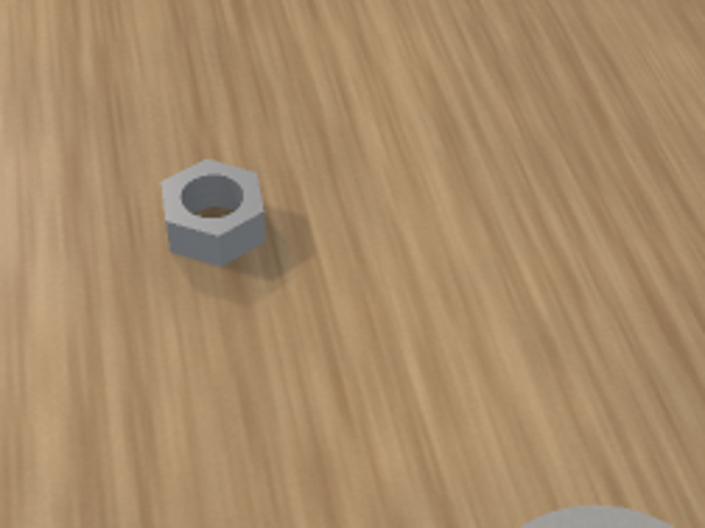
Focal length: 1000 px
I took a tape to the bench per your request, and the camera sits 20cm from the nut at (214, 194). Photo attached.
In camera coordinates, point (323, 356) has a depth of 18.2cm.
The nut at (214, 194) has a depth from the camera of 20cm.
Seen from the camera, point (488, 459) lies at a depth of 16.9cm.
